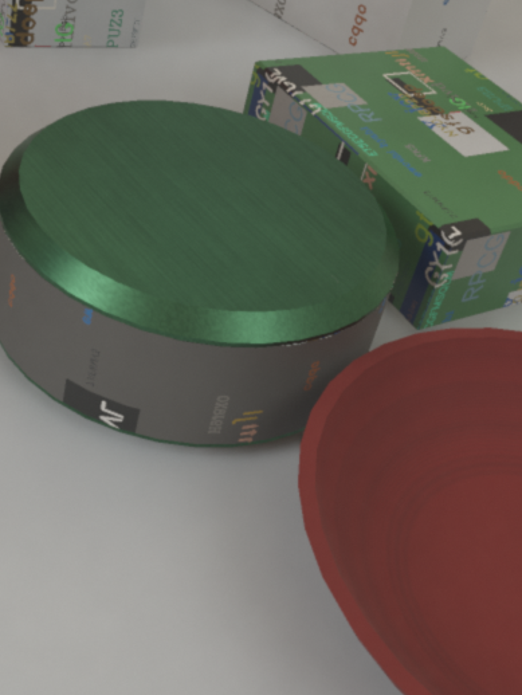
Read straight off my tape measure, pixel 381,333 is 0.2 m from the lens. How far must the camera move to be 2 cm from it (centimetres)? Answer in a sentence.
That would be 18 cm.
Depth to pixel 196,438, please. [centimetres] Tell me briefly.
Depth: 16.2 cm.
